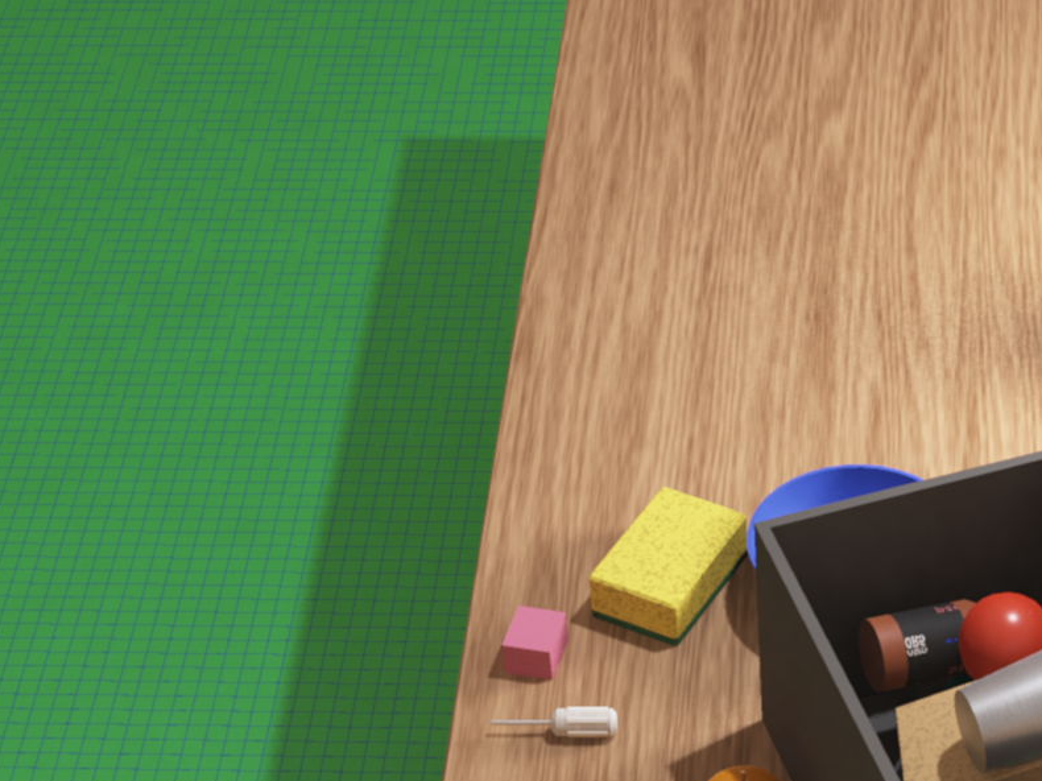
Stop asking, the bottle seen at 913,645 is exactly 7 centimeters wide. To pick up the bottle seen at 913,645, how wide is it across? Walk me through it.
Actual size = 7.0 cm (given)
So the width is 7.0 cm.
